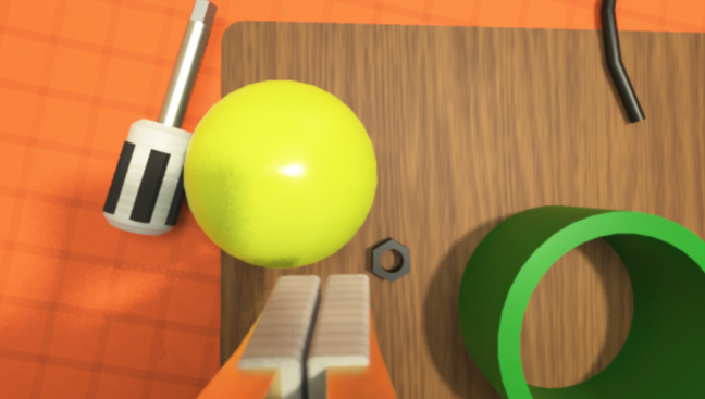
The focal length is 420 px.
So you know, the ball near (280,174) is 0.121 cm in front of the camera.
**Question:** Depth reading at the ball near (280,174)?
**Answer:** That 0.121 cm doesn't fit this picture. I'd estimate 0.121 metres.

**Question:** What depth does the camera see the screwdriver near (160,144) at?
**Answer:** The camera is 0.161 metres from the screwdriver near (160,144).

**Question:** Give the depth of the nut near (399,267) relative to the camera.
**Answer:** Depth: 0.185 metres.

